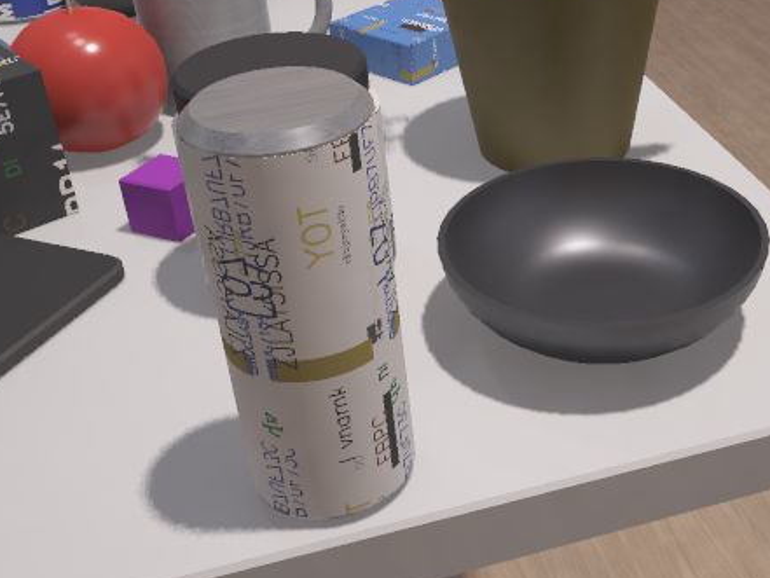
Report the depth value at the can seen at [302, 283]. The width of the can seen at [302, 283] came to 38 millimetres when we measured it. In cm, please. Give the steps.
Physical size = 3.8 cm (your figure)
Edges: (214, 303), (394, 282)
Size in pixels = √((394 - 214)² + (303 - 282)²) = 181 px
Focal length ≈ 1090 px
Depth = focal length · physical size / size in pixels = 1090 · 3.8 / 181 = 22.9 cm
